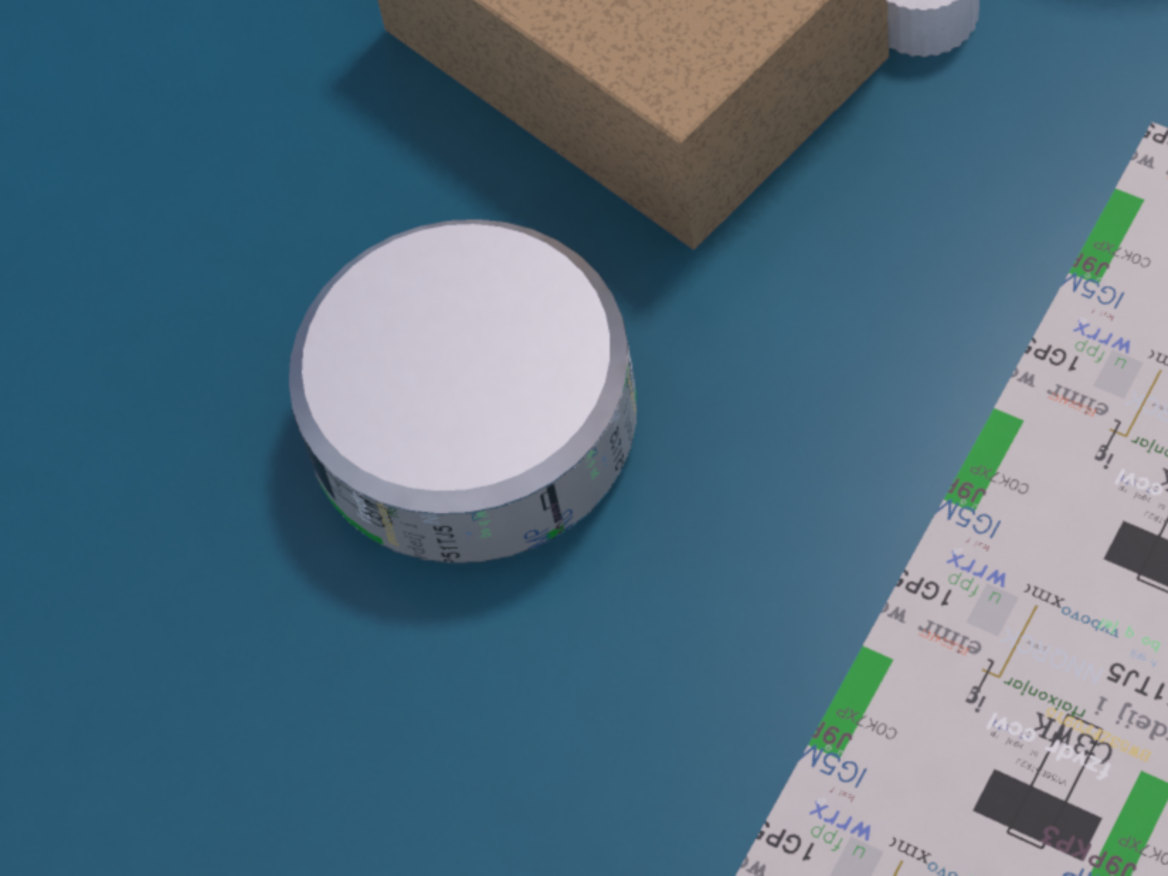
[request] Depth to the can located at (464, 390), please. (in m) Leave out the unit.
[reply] 0.792
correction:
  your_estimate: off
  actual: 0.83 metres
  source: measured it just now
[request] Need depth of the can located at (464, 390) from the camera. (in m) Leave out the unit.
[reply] 0.83
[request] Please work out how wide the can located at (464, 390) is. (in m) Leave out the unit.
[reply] 0.088
